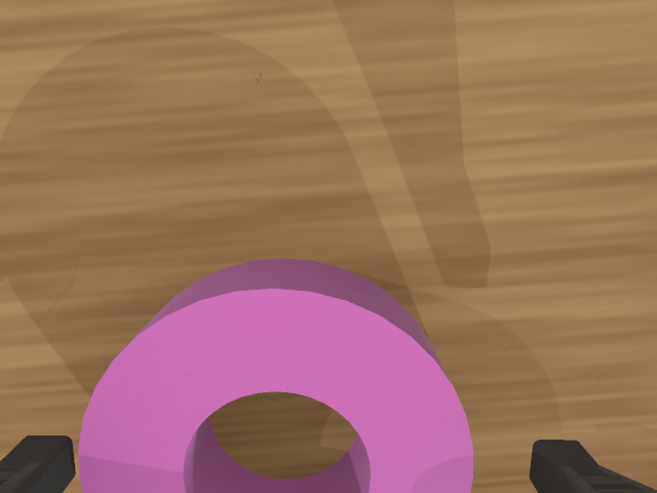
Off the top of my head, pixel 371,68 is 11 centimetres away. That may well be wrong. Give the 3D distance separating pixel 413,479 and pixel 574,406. ~4.2 centimetres.
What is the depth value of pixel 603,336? ~9.6 centimetres.
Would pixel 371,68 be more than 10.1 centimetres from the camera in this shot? No.
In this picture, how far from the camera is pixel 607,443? ~10.1 centimetres.
